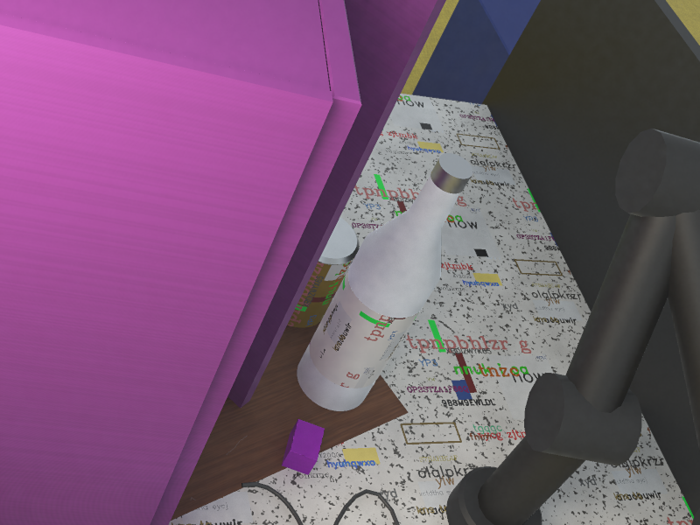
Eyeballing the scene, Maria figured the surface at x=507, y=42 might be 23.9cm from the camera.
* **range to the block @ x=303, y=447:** 88.7cm
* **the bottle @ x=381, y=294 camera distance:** 84.4cm
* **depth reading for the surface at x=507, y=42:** 242.5cm
